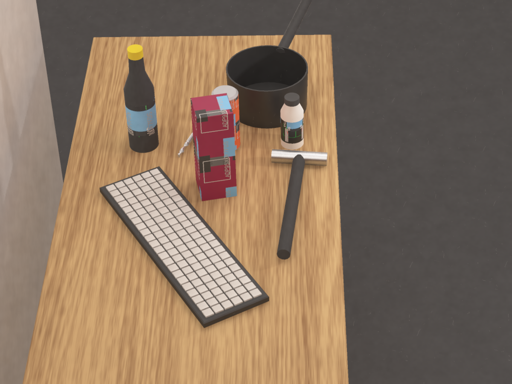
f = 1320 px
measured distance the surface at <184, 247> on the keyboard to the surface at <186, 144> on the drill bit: 1 ft
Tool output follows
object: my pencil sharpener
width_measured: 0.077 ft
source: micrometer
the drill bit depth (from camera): 9 ft
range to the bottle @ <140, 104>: 9 ft
